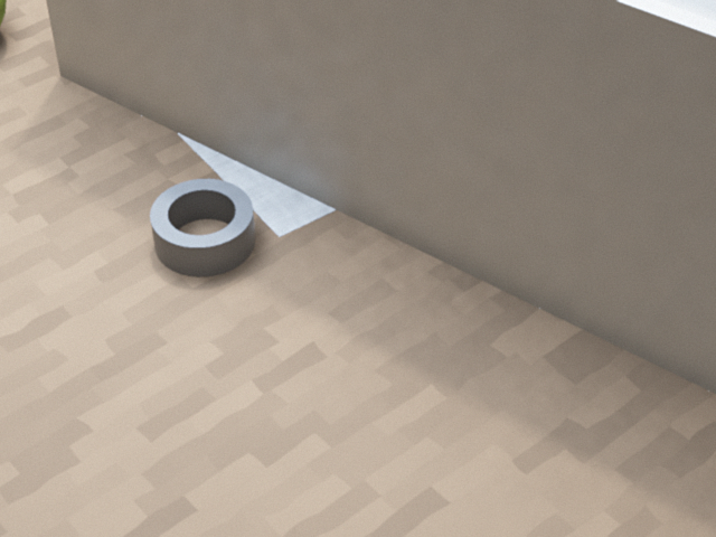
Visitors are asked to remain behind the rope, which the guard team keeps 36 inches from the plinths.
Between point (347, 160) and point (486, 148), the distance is 3.4 inches.
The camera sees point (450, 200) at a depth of 24.8 inches.
